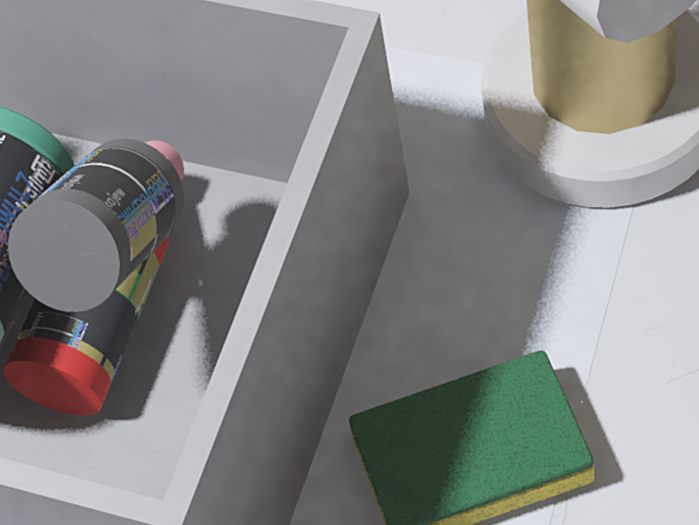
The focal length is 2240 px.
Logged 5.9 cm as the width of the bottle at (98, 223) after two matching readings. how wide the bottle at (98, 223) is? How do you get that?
Real size ~ 5.9 cm, as given
So the width is 5.9 cm.
